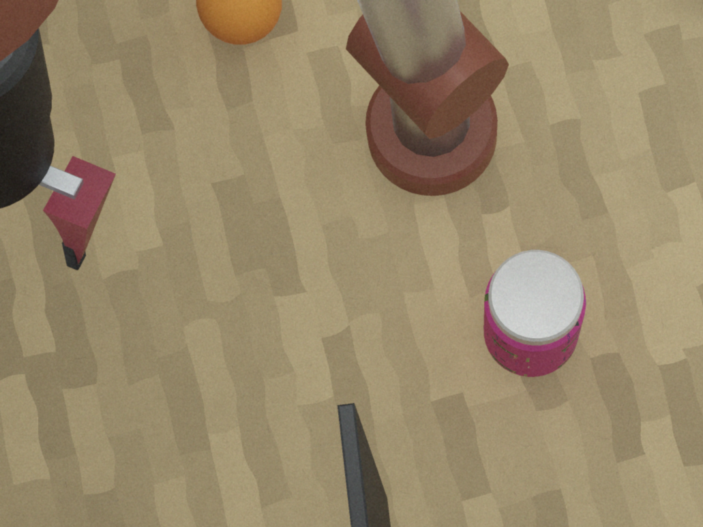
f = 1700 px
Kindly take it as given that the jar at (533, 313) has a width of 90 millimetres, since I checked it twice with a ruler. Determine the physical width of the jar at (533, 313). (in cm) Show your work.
Physical size = 9.0 cm (given)
No estimate is needed, so the answer is 9.0 cm.
